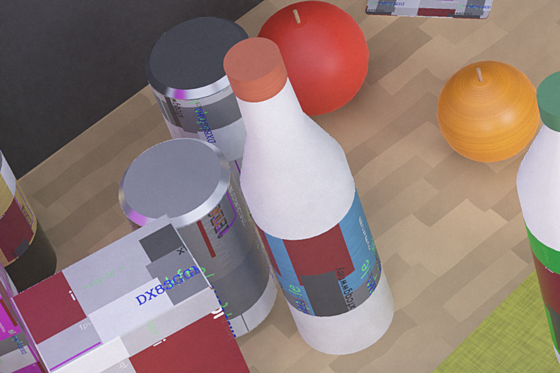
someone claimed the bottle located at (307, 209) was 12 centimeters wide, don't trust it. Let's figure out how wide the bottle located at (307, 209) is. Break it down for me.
Depth ≈ 108.3 cm
Endpoints: (250, 212), (352, 178)
Size in pixels = √((352 - 250)² + (212 - 178)²) = 108 px
Focal length ≈ 1980 px
True size = depth × size in pixels / focal length = 108.3 × 108 / 1980 = 5.9 cm
